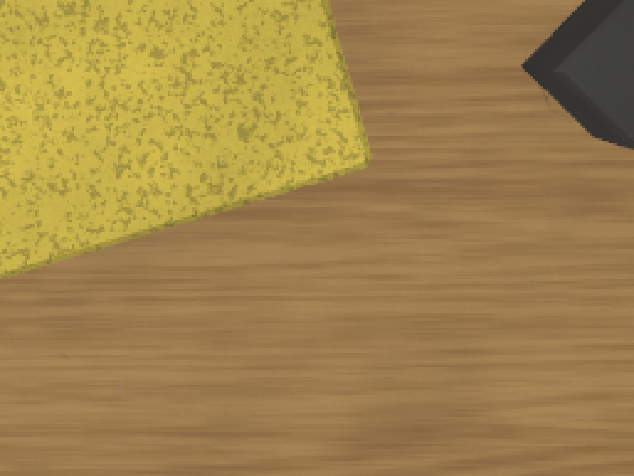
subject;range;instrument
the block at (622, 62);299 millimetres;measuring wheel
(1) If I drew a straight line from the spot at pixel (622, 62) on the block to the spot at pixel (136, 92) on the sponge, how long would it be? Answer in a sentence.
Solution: The 3D distance between the spot at pixel (622, 62) on the block and the spot at pixel (136, 92) on the sponge comes to 139 millimetres.
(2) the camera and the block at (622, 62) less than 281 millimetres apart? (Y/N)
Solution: N
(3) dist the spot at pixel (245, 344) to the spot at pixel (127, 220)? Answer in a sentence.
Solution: A straight line from the spot at pixel (245, 344) to the spot at pixel (127, 220) would be 72 millimetres long.
